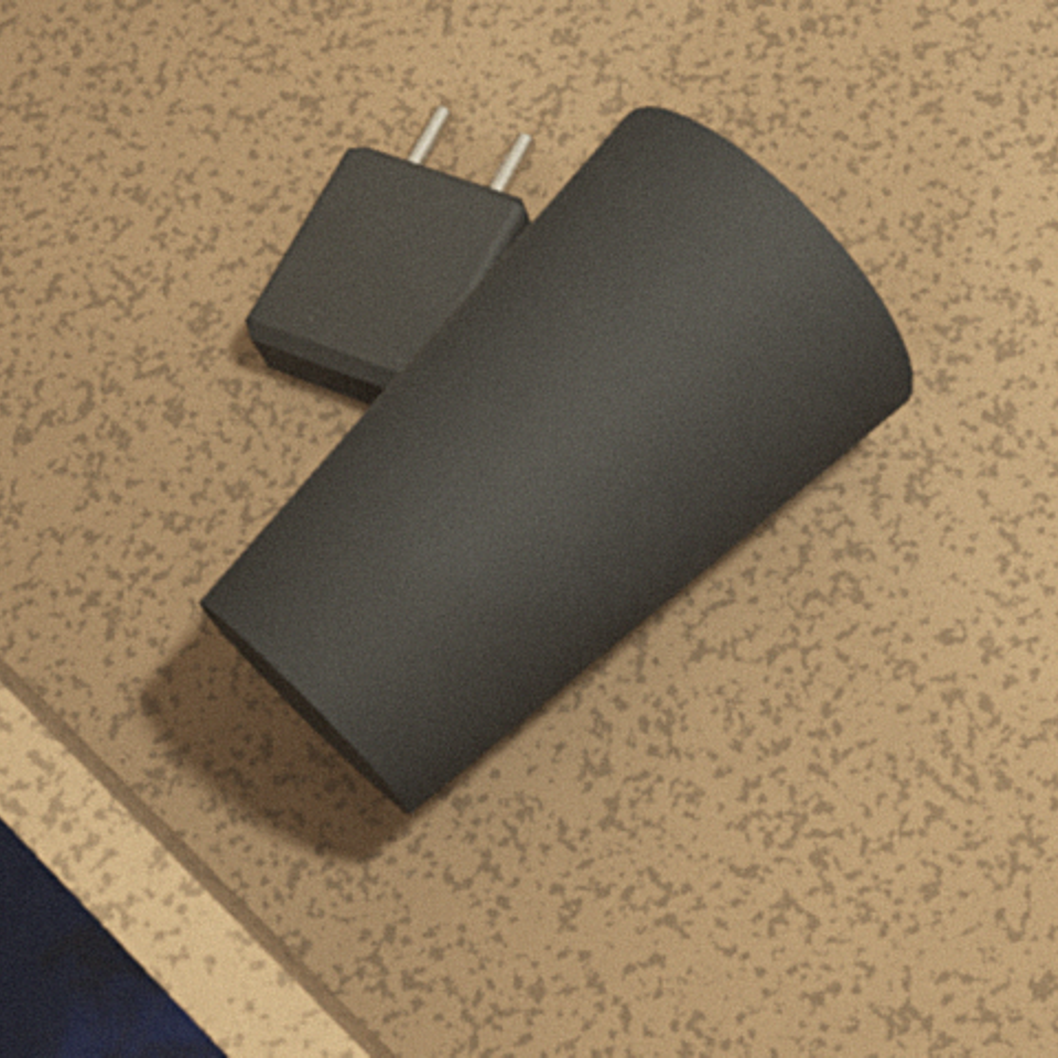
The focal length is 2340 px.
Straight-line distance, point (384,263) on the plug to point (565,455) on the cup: 9.4 centimetres.
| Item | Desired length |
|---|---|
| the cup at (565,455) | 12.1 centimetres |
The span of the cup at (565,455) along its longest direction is 11.7 centimetres.
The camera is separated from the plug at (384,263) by 45.2 centimetres.
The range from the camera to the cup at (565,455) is 37.8 centimetres.
